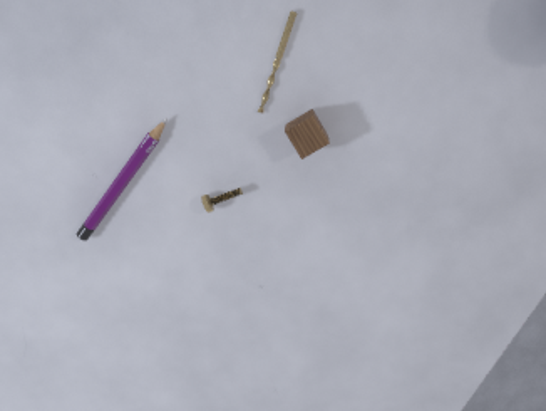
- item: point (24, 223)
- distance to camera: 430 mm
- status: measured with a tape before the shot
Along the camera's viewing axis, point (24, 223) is 430 mm out.
